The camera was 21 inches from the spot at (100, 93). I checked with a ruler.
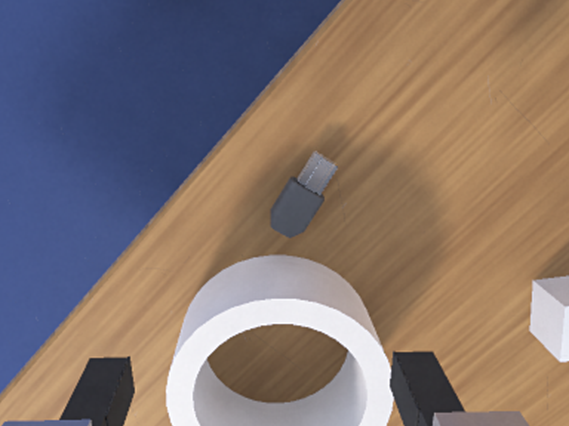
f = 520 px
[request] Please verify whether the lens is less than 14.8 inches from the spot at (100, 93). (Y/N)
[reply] N.
